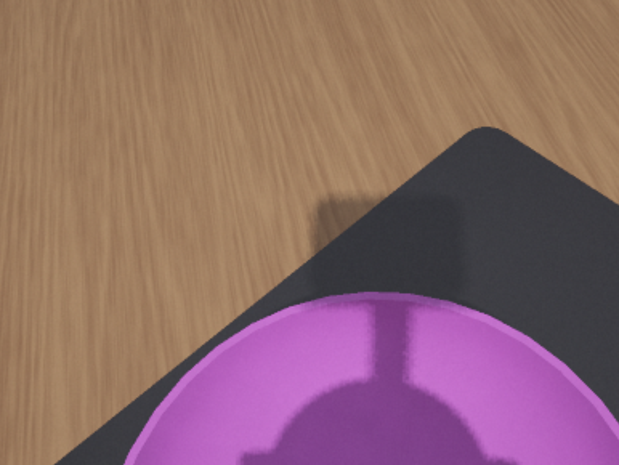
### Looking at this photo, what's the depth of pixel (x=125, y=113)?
Approximately 0.35 metres.

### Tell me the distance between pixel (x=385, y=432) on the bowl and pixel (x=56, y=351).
Close to 0.15 metres.

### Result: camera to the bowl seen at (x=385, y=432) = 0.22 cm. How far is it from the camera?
That 0.22 cm doesn't fit this picture. I'd estimate 0.22 metres.

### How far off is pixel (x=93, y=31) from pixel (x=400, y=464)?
~0.33 metres

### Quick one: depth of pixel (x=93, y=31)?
Approximately 0.4 metres.

